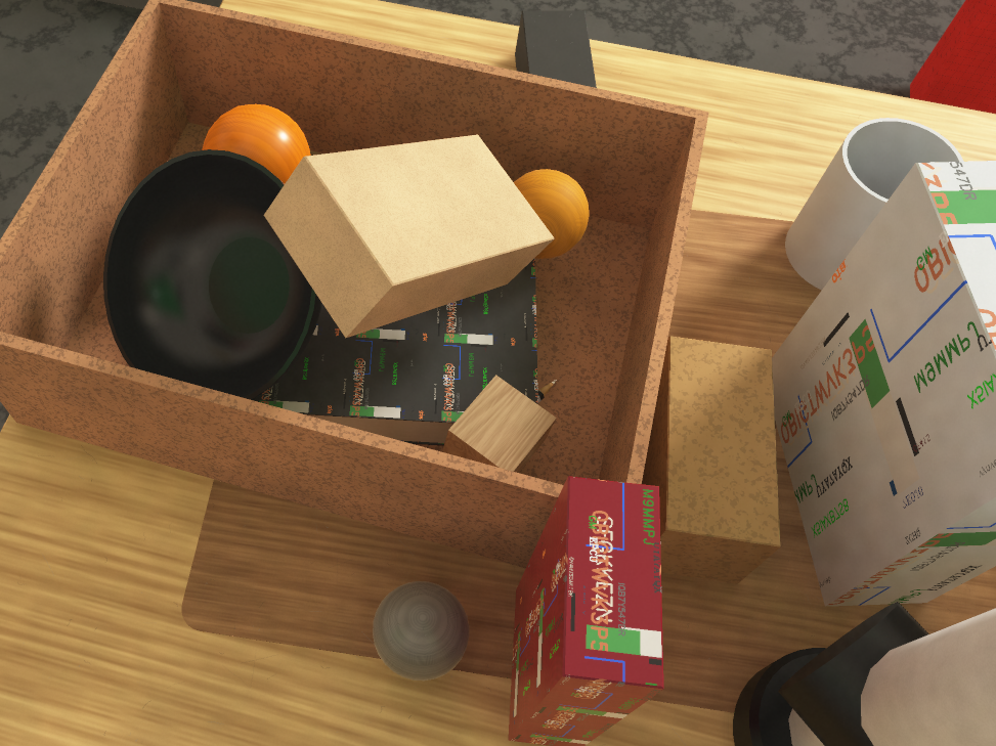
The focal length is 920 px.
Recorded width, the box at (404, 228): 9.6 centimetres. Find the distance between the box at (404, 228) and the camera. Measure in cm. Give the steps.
True size = 9.6 cm (given)
Edge pixels: (382, 146), (436, 307)
Size in pixels = √((436 − 382)² + (307 − 146)²) = 170 px
Distance = focal length × true size ÷ size in pixels = 920 × 9.6 ÷ 170 = 52.0 cm
